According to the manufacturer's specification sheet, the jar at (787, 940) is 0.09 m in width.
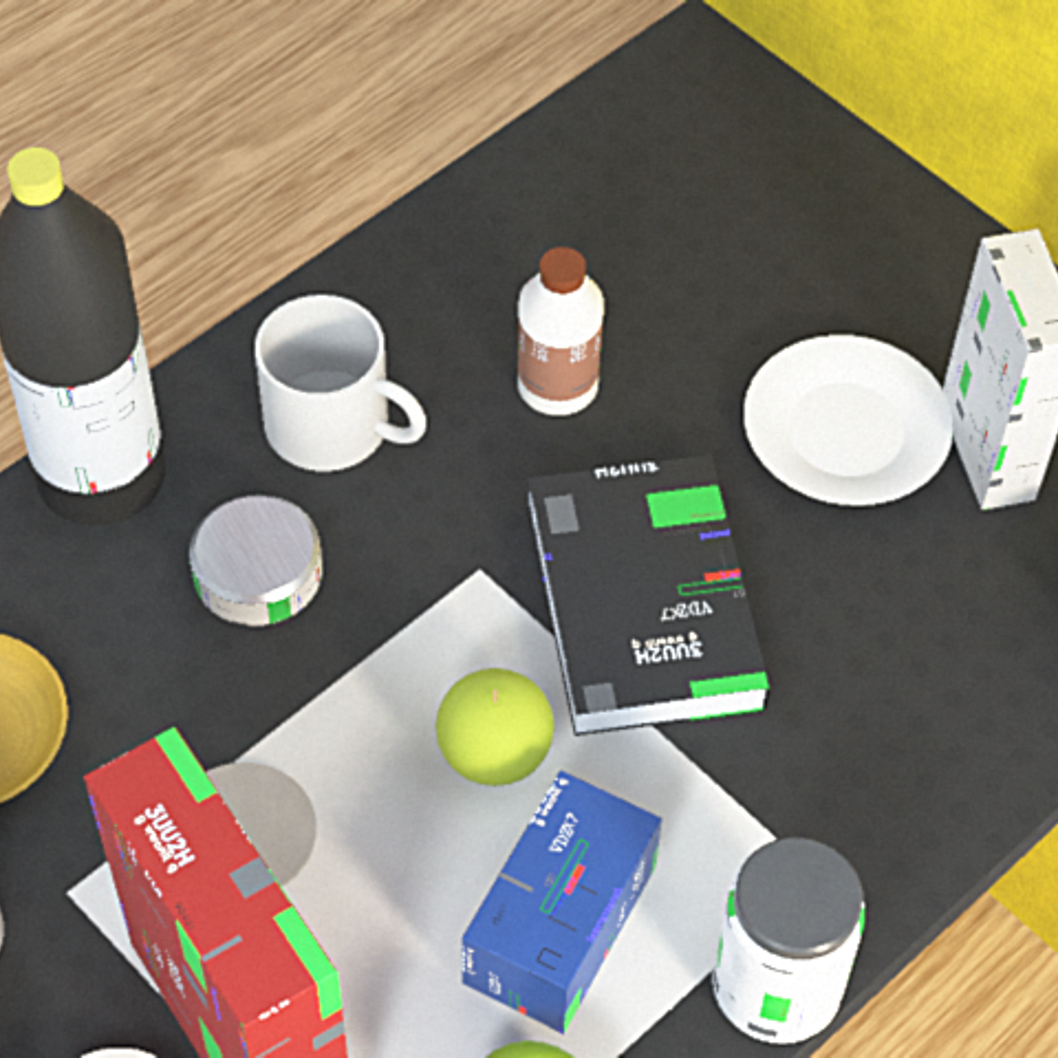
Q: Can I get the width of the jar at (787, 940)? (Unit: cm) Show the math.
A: Physical size ≈ 9.0 cm (your figure)
No estimate is needed, so the answer is 9.0 cm.
